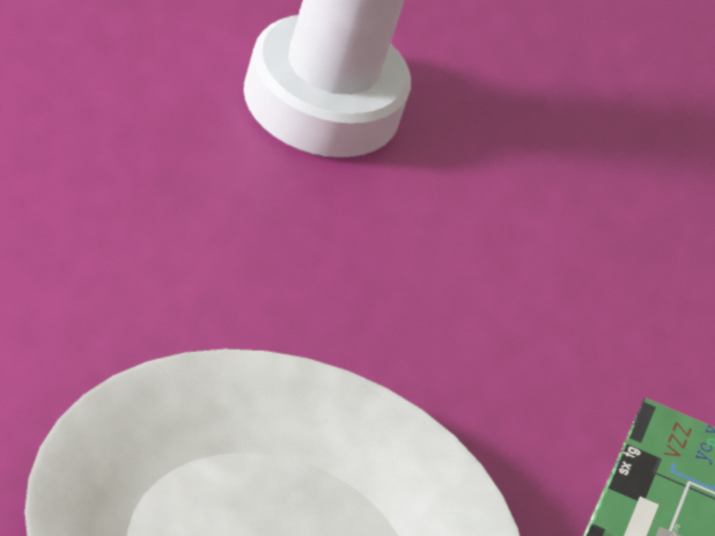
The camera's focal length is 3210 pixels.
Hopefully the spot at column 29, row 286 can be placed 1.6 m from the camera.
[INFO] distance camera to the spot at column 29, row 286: 1.7 m
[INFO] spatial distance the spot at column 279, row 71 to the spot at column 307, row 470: 0.3 m
